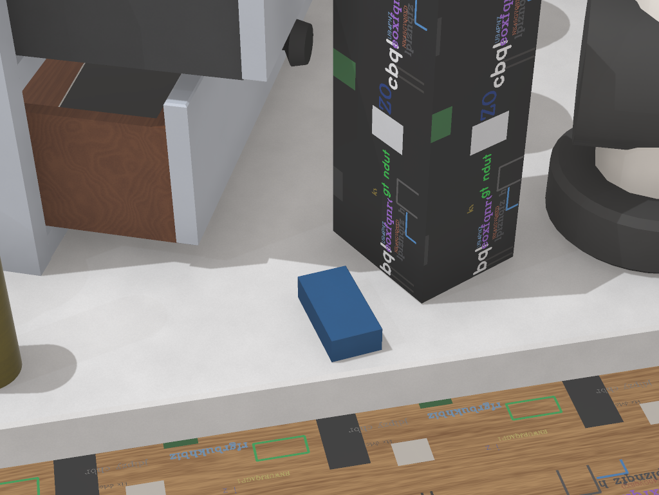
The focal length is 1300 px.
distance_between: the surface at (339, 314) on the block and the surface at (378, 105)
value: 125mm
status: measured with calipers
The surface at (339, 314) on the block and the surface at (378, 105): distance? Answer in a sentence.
The Euclidean distance from the surface at (339, 314) on the block to the surface at (378, 105) measures 125mm.
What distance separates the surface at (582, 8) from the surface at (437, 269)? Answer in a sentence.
From the surface at (582, 8) to the surface at (437, 269) it is 403mm.
